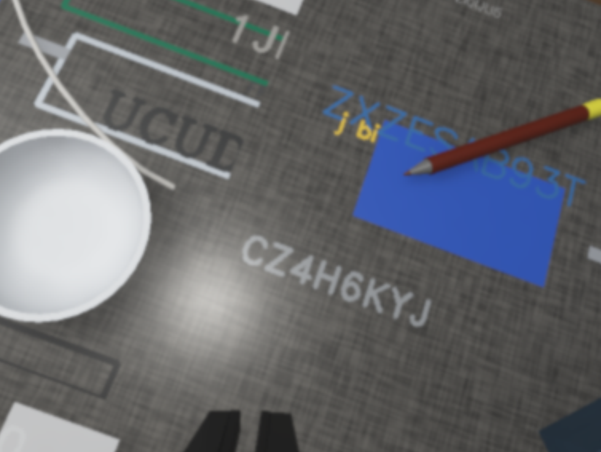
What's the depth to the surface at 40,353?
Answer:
~225 millimetres.
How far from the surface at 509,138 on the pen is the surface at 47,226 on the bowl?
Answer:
~244 millimetres.
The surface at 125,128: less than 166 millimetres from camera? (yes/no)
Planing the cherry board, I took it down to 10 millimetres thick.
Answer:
No.
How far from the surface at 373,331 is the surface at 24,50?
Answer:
~236 millimetres.
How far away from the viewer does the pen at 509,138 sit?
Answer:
~260 millimetres.
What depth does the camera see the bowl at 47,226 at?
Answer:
~232 millimetres.
